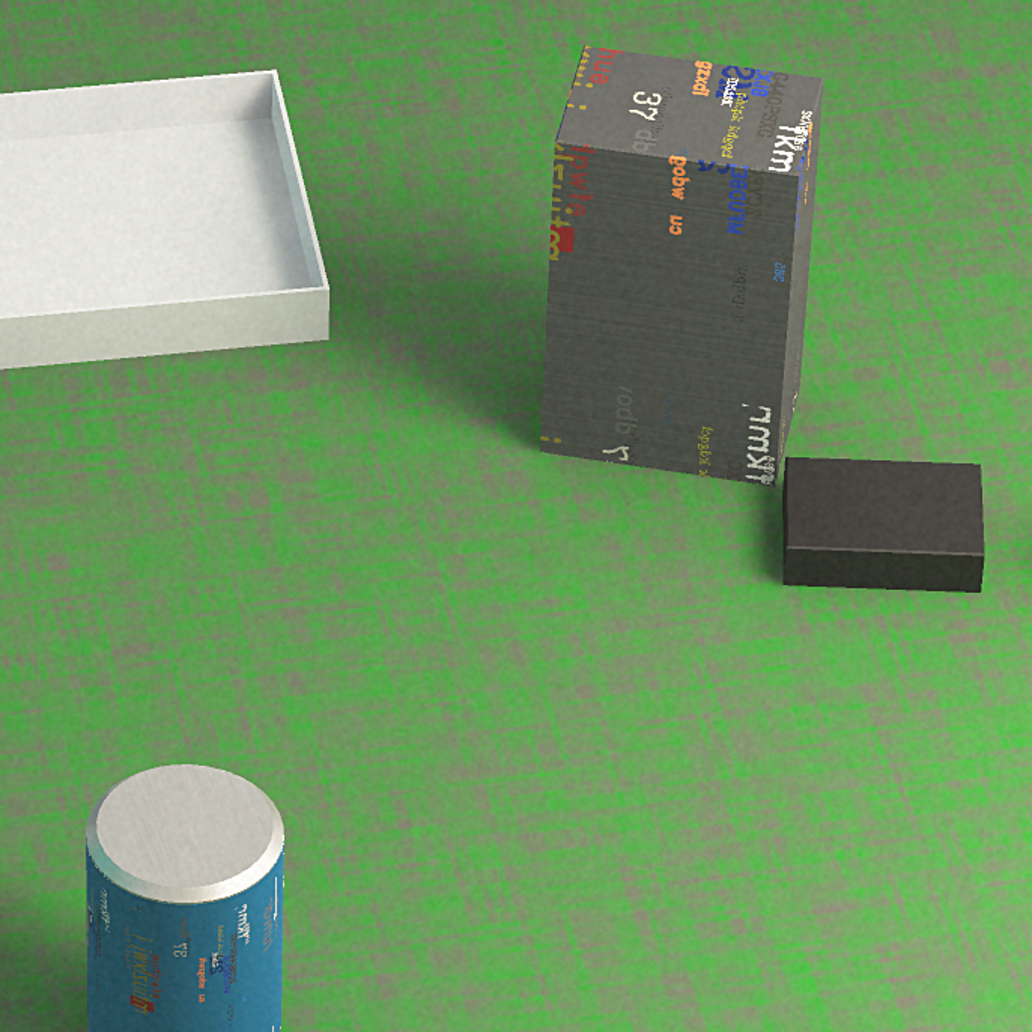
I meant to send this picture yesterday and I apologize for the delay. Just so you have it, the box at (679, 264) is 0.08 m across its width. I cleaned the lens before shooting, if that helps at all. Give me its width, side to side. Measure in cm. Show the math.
Actual size ≈ 8.0 cm (as stated)
Answer: 8.0 cm
